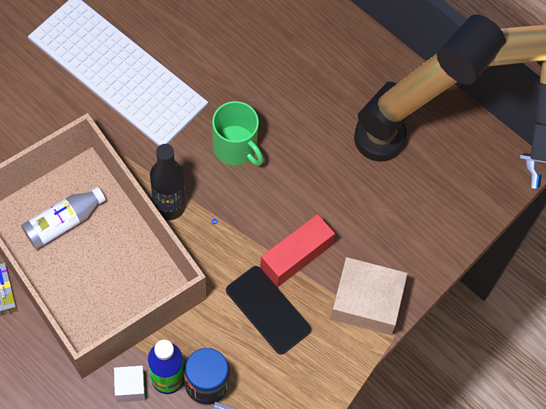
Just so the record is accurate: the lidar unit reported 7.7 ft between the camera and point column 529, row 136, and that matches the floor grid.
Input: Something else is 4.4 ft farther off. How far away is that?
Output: 12.1 ft
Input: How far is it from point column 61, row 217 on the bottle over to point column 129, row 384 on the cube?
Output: 1.1 ft
